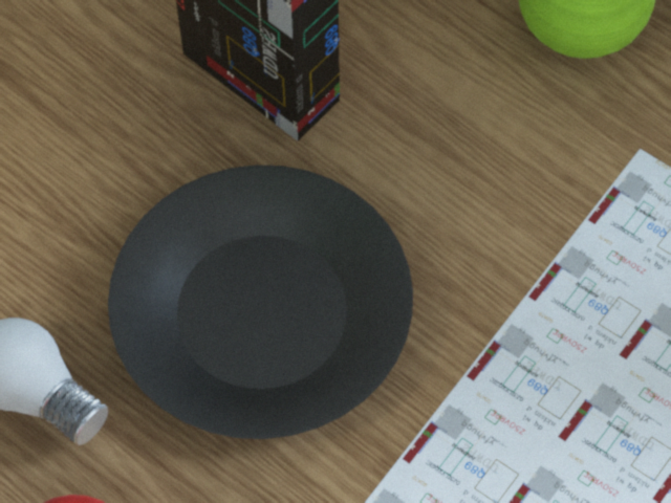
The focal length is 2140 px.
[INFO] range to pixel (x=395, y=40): 1.249 meters.
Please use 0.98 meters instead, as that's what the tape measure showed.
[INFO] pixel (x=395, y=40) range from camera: 0.98 meters.
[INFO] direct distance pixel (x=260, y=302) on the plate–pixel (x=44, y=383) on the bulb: 0.103 meters.
